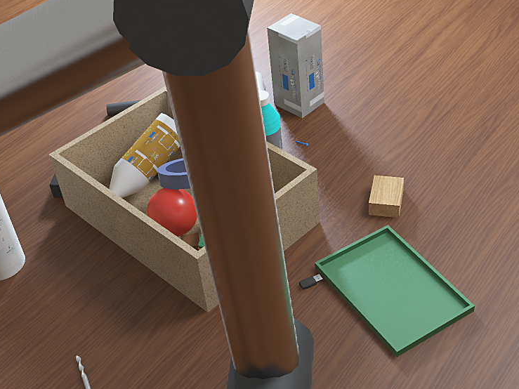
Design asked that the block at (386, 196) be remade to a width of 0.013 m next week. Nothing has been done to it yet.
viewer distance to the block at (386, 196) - 1.399 m
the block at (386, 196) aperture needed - 0.054 m
